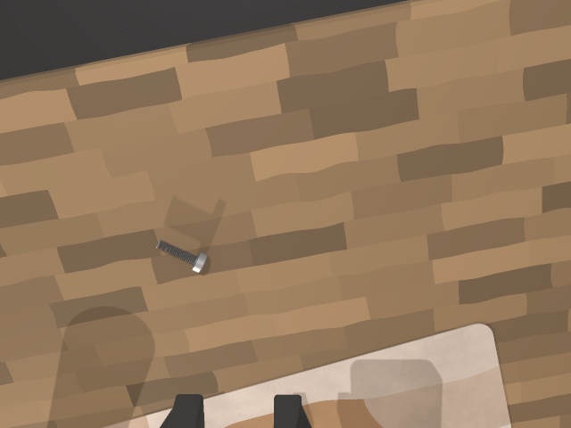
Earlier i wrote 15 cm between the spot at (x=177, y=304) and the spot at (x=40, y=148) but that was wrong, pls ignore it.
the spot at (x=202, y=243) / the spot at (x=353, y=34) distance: 14 cm
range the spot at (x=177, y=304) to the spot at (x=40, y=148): 12 cm
